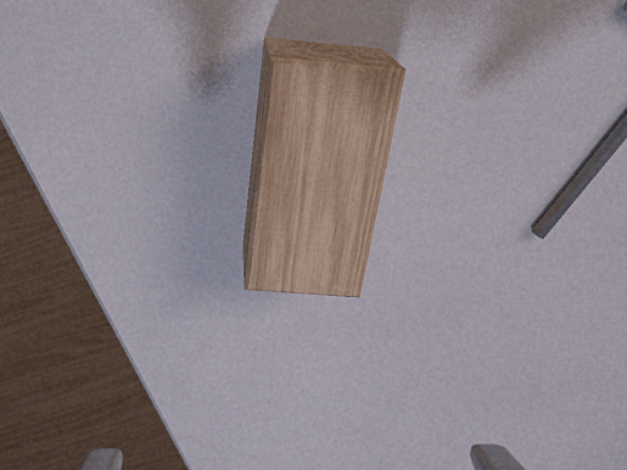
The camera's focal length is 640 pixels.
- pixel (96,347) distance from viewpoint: 119.5 cm.
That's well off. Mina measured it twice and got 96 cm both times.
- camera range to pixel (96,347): 96 cm.
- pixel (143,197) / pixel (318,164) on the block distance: 4.9 cm.
